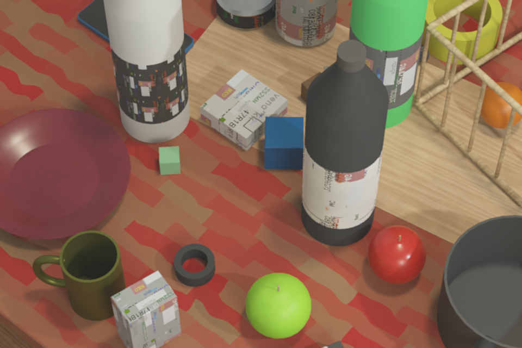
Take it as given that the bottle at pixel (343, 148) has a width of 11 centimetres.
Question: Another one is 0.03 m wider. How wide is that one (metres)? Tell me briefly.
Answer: That comes to 0.14 m.

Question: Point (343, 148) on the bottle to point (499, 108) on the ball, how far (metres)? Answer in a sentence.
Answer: The straight-line distance between point (343, 148) on the bottle and point (499, 108) on the ball is 0.4 m.

